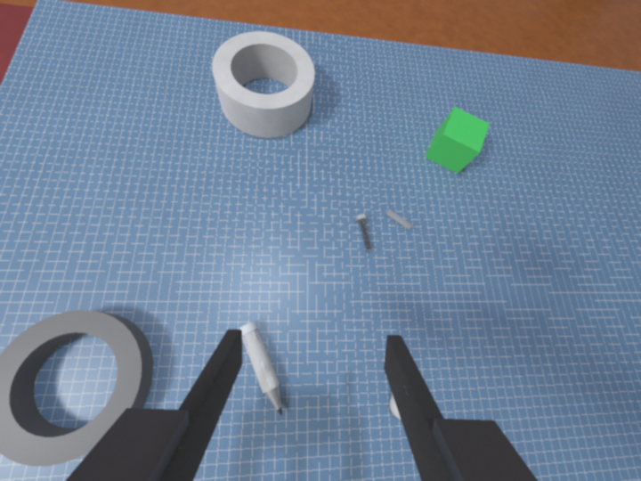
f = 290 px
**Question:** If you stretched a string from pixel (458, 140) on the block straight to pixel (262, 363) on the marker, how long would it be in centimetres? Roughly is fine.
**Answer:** 32

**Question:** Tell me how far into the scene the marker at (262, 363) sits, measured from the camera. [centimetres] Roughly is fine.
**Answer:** 26

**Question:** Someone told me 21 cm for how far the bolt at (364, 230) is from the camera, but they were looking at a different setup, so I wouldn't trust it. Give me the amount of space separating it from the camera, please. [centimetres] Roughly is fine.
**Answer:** 33

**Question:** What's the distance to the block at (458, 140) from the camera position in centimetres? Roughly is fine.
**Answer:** 34

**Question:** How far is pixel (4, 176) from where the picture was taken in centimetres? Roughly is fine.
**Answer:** 30

